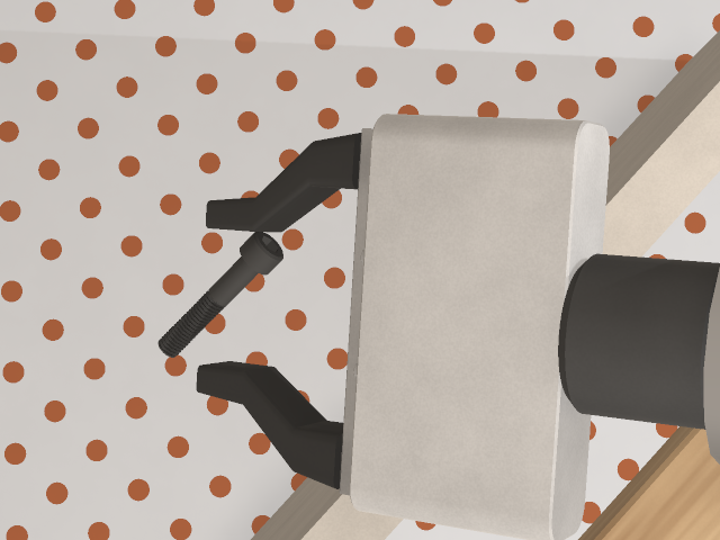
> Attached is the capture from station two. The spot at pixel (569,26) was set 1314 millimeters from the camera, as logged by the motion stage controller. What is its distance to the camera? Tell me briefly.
The depth is 1314 millimeters.
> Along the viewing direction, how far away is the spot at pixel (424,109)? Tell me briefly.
1308 millimeters.
